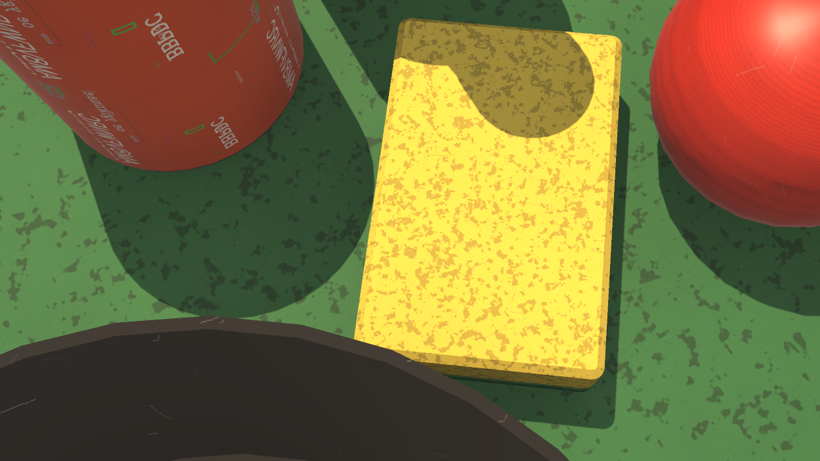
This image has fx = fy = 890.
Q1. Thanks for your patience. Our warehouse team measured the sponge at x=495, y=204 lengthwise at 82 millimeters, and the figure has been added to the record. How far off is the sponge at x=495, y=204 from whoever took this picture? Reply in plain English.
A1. That's 196 millimeters.

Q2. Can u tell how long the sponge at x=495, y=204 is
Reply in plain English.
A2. I'll go with the given 82 millimeters.

